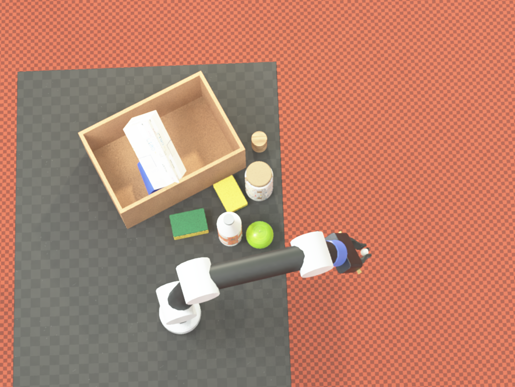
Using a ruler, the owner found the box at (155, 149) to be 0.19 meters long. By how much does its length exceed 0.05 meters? That would be 0.14 meters.
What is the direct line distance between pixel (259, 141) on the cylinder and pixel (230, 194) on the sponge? I get 0.16 meters.
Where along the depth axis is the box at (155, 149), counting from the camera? Depth: 3.12 meters.
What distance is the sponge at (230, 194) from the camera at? Depth: 3.29 meters.
